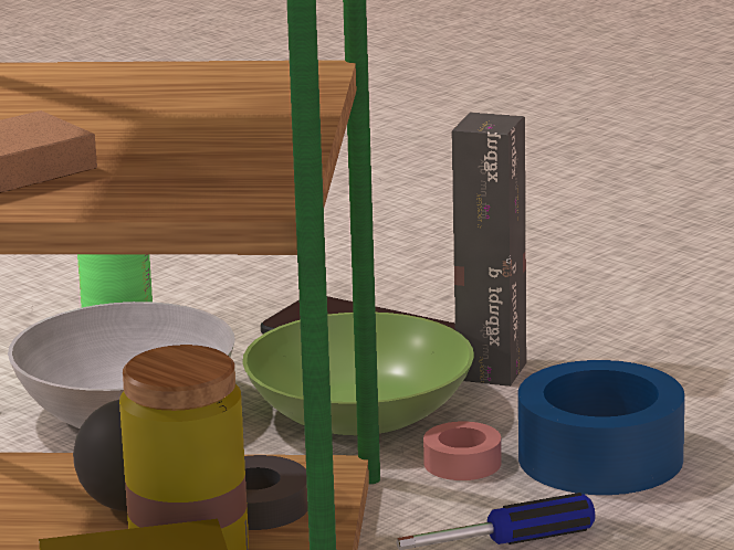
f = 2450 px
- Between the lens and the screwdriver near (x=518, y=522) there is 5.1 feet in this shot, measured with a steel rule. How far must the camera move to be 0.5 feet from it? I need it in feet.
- It works out to 4.6 feet.
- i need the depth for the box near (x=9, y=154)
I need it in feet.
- 4.4 feet from the camera.
